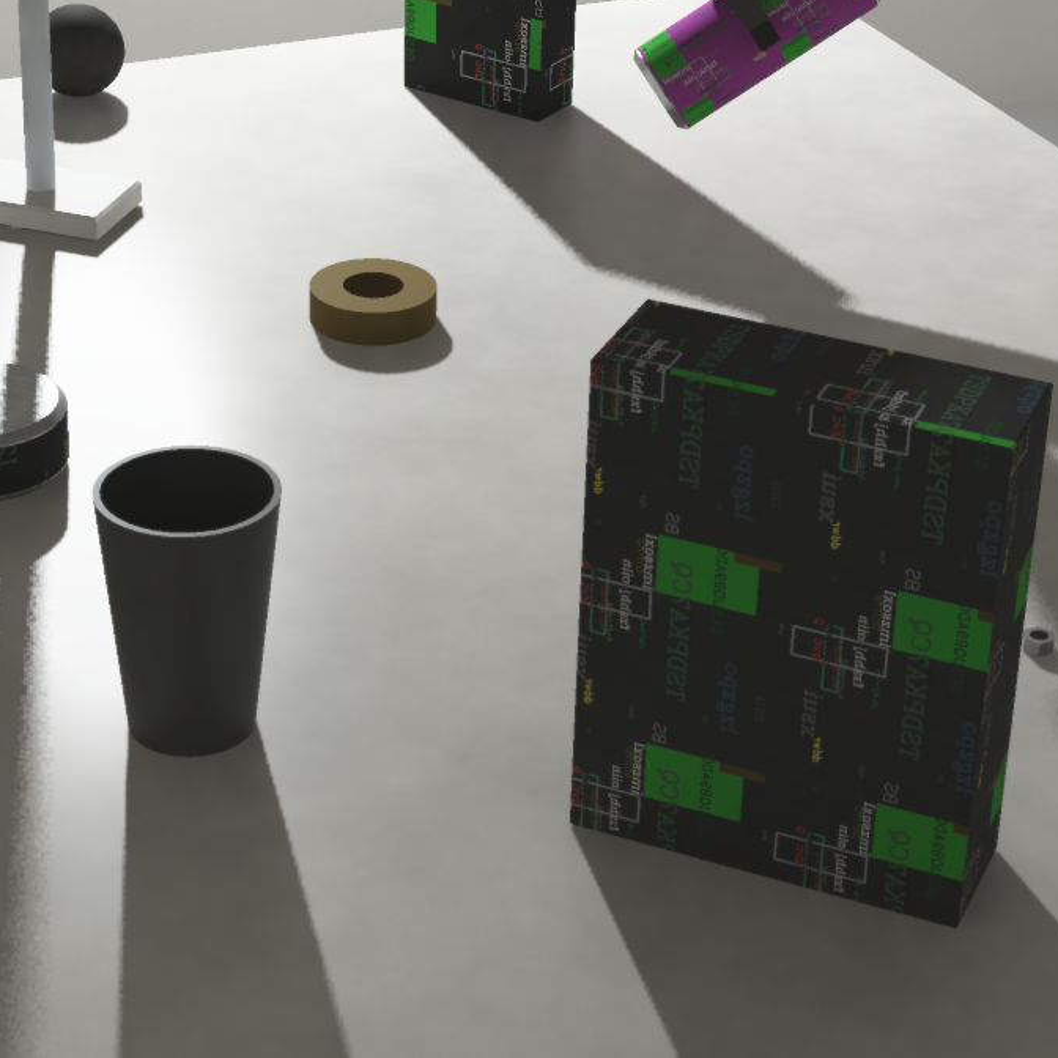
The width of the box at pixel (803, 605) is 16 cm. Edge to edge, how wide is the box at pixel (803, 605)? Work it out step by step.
Real size: about 16.0 cm, as given
There's nothing to calculate: the width is 16.0 cm.
